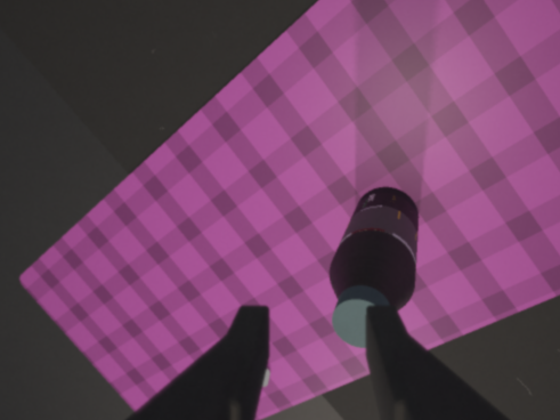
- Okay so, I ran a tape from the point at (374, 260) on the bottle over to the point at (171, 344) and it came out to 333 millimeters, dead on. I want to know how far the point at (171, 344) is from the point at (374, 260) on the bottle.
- 333 millimeters
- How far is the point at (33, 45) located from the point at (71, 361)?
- 1704 millimeters
